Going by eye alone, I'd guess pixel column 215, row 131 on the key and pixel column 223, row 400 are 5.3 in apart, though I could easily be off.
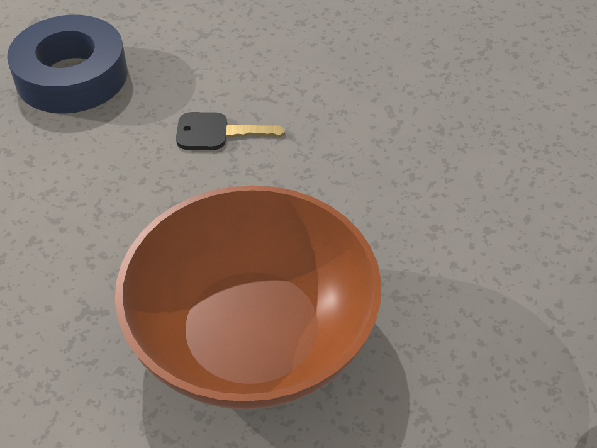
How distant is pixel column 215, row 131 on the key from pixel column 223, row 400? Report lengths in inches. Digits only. 7
